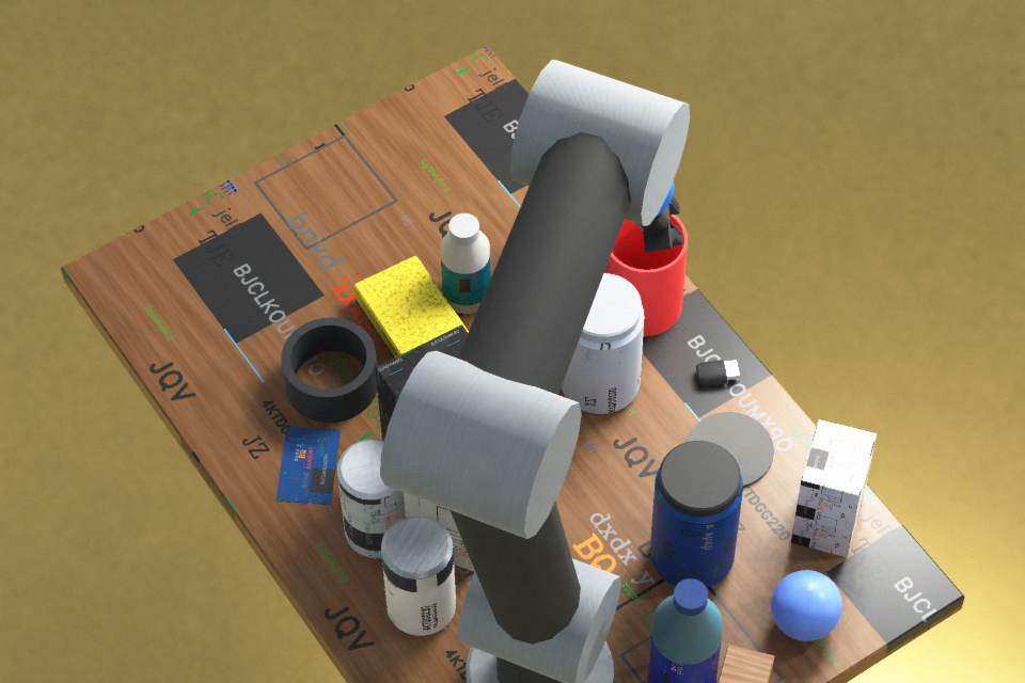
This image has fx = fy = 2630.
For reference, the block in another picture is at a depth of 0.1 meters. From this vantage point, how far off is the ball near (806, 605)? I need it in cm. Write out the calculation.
Actual size ≈ 6.5 cm
Edges: (771, 605), (841, 605)
Size in the image = 841 − 771 = 70 px
Distance from the camera = focal length × actual size / size in the image = 2630 × 6.5 / 70 = 244.2 cm
